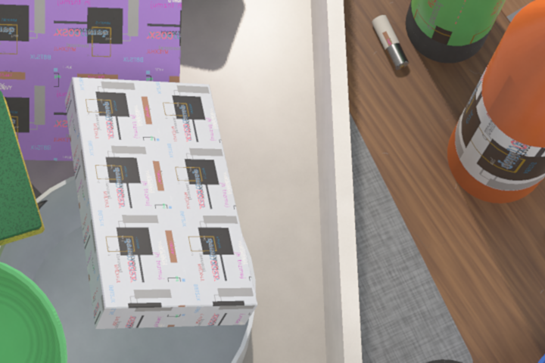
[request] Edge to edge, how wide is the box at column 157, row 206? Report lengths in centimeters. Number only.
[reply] 11.3
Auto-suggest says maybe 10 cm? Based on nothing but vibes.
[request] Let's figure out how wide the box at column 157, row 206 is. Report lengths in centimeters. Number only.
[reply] 11.3
